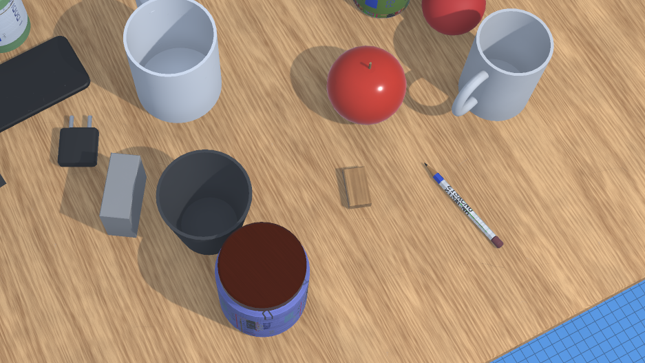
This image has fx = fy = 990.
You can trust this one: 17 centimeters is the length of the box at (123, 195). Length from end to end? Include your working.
Actual size ≈ 17.0 cm (your figure)
No estimate is needed, so the answer is 17.0 cm.
